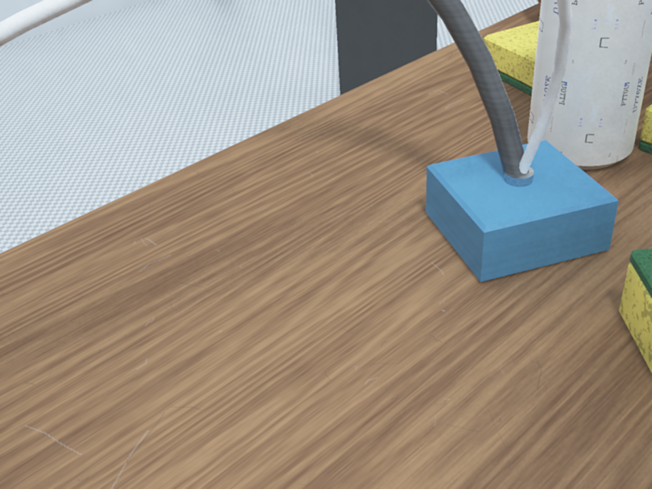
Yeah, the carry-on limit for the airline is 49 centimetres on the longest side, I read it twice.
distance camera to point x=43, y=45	329 centimetres
